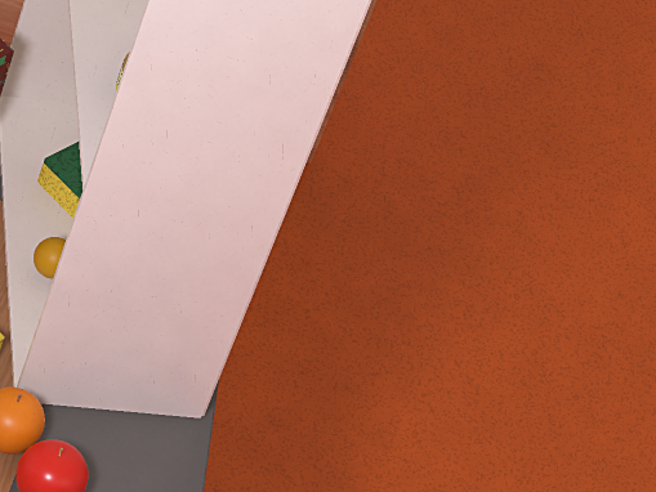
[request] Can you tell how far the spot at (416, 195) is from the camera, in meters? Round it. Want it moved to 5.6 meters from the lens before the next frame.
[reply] ~4.9 meters
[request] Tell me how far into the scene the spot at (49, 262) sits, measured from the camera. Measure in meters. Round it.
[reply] ~3.5 meters
